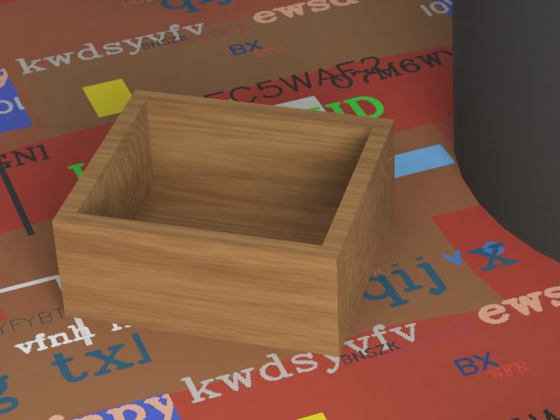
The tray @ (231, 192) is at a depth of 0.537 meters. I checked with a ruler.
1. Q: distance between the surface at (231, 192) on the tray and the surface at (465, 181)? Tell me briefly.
I get 0.069 meters.
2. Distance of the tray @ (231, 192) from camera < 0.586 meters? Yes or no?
Yes.
